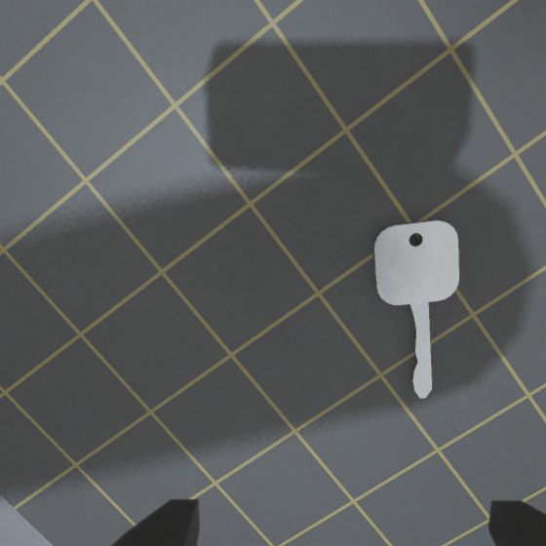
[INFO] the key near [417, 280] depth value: 133 millimetres.
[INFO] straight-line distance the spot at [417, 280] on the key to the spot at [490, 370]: 40 millimetres.
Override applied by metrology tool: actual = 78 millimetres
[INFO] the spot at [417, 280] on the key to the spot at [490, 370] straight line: 78 millimetres.
